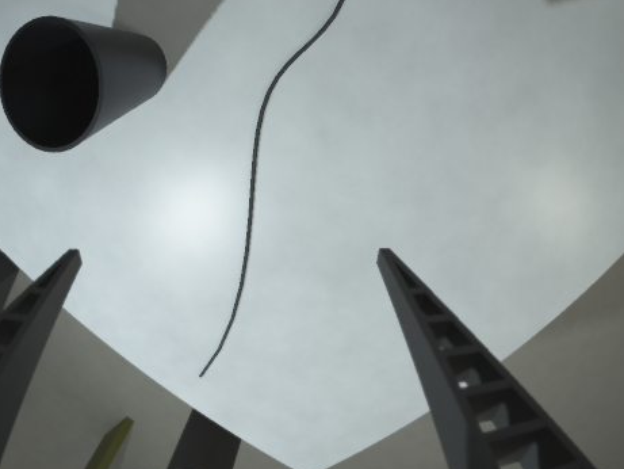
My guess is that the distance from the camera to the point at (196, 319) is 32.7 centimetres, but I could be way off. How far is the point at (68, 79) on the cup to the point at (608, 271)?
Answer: 149.4 centimetres
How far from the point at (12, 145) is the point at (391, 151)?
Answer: 35 centimetres
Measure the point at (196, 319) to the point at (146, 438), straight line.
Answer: 168.5 centimetres
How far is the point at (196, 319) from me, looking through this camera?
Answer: 39.5 centimetres
